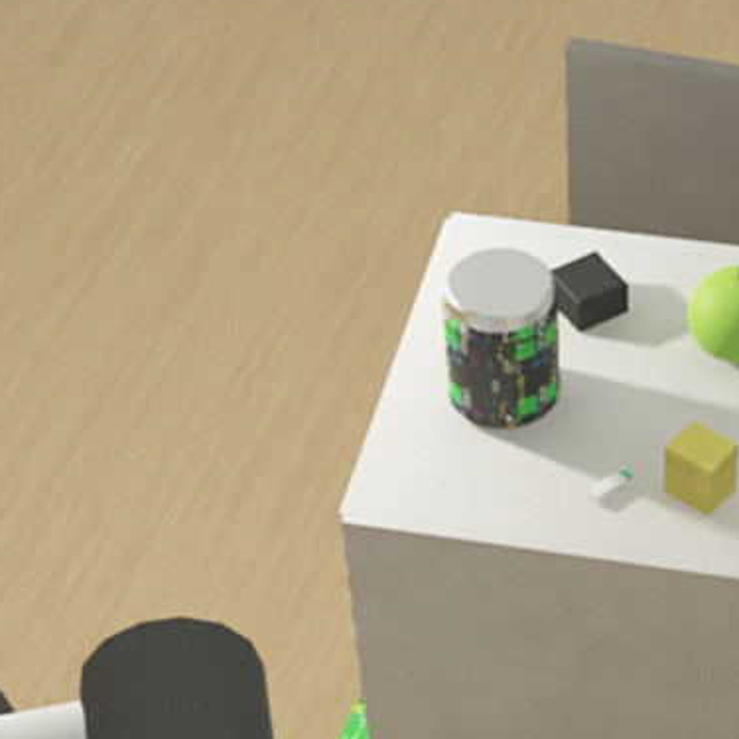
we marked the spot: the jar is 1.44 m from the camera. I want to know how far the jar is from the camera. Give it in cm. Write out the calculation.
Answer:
Distance = 144.0 cm (as stated)
There's nothing to calculate: the depth is 144.0 cm.
